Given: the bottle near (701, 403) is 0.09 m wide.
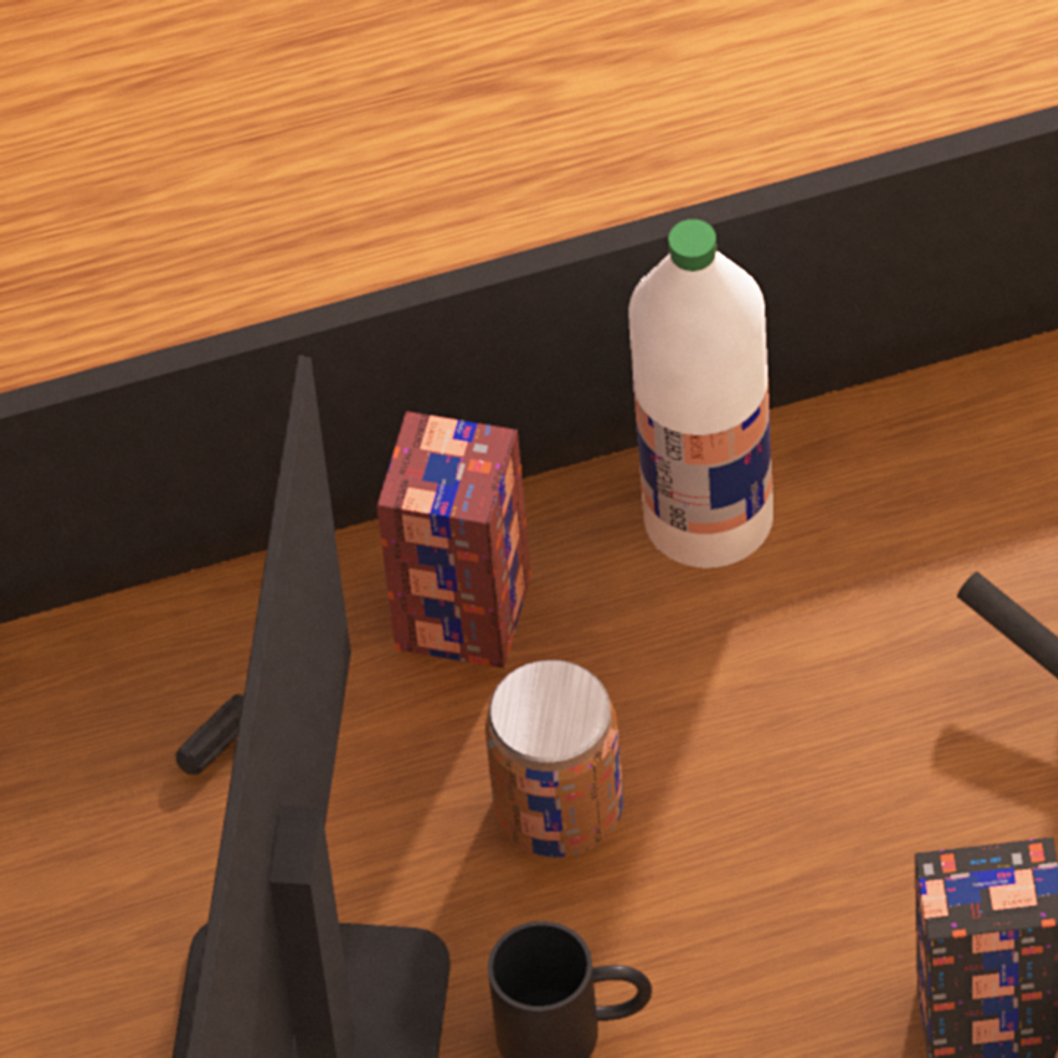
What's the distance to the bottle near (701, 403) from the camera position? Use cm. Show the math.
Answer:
Real span = 9.0 cm (as stated)
Edges: (636, 397), (767, 388)
Span in pixels = sqrt((767 - 636)**2 + (397 - 388)**2) = 131 px
Focal length ~ 6980 px
Distance = focal length * real span / span in pixels = 6980 * 9.0 / 131 = 479.5 cm
